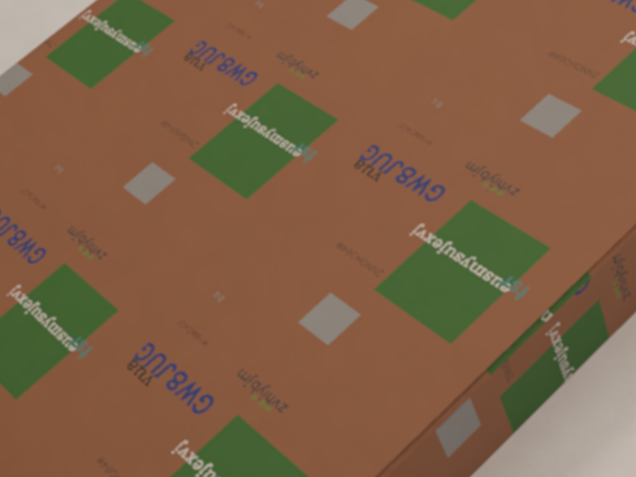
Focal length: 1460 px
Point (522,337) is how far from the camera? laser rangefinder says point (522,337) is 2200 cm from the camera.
About 26.2 cm, going by the photo. Is 2200 cm a typo?

